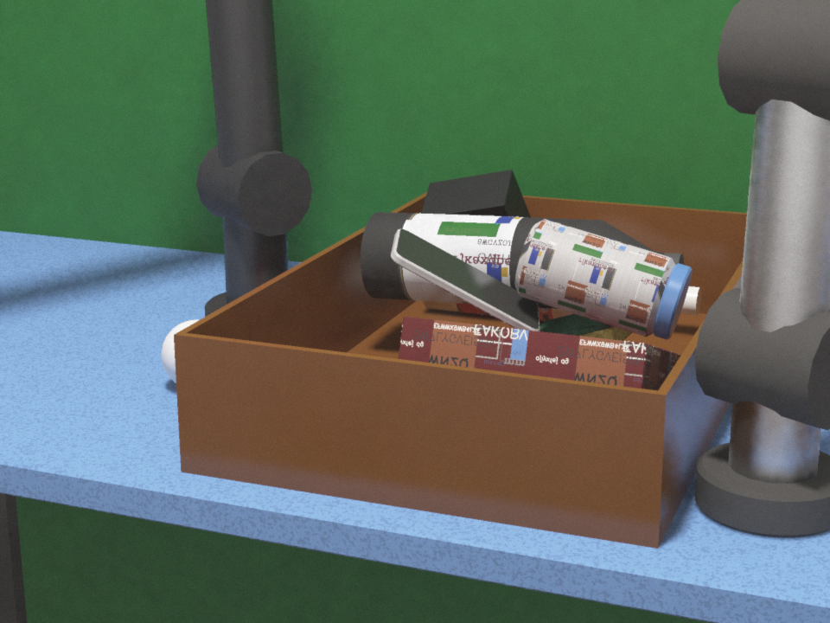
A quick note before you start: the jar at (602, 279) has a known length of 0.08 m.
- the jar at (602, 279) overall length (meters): 0.08
